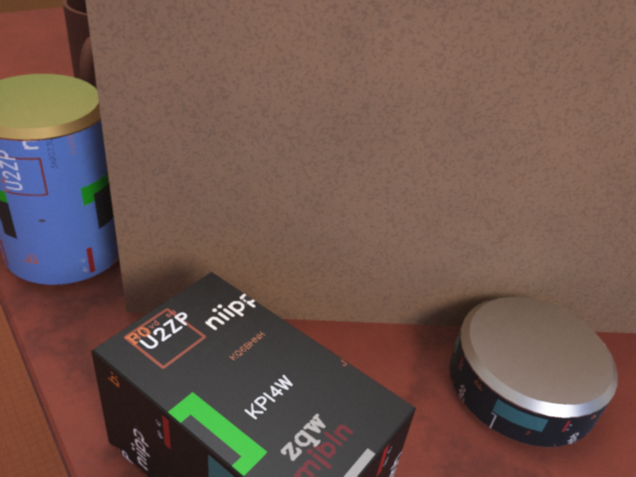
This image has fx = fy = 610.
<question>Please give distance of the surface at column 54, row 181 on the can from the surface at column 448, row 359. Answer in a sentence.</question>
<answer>The distance is about 246 millimetres.</answer>
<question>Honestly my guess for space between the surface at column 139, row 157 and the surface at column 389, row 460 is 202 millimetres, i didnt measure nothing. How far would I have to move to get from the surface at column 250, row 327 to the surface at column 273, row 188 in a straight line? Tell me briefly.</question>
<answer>Approximately 78 millimetres.</answer>
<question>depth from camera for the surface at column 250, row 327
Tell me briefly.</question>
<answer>277 millimetres.</answer>
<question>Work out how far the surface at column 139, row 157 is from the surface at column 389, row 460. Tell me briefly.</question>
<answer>184 millimetres</answer>
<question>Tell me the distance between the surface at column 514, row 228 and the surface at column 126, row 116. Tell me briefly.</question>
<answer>About 213 millimetres, straight-line.</answer>
